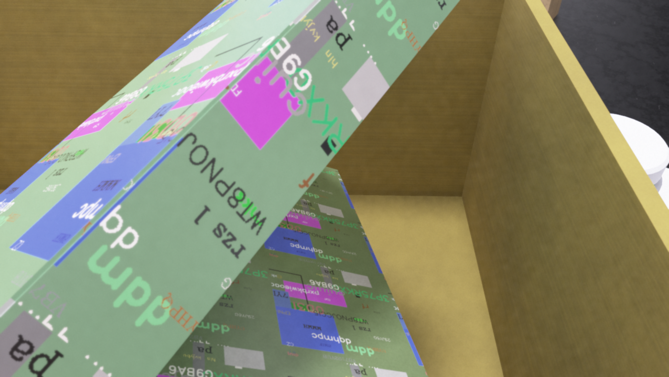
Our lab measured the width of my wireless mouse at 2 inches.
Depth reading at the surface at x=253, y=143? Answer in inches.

5.7 inches.

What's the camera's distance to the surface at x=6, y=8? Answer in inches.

13.1 inches.

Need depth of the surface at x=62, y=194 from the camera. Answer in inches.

6.2 inches.

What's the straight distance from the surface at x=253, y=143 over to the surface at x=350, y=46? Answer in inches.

1.7 inches.

